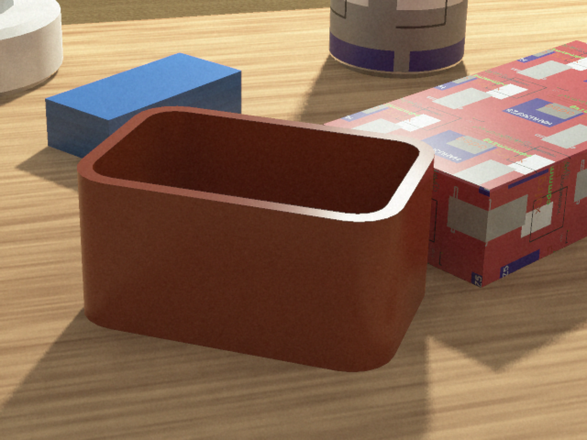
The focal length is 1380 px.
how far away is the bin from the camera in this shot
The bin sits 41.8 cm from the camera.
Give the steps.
Depth = 41.8 cm, as given
Answer: 41.8 cm
